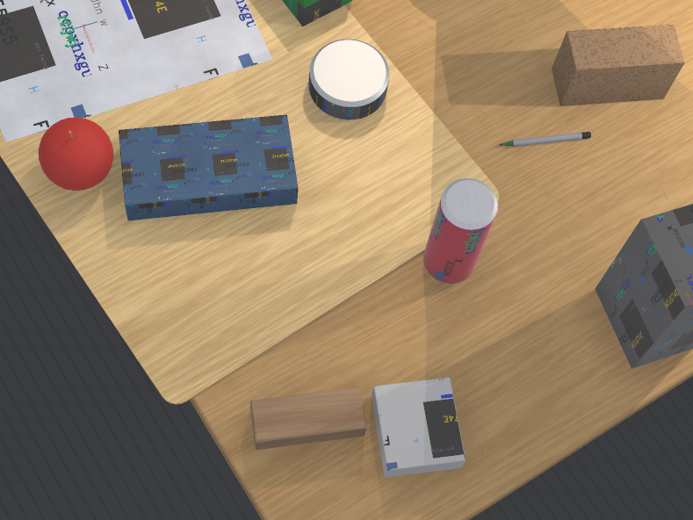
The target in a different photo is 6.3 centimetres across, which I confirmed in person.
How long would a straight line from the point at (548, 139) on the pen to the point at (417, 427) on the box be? Approx. 36.3 centimetres
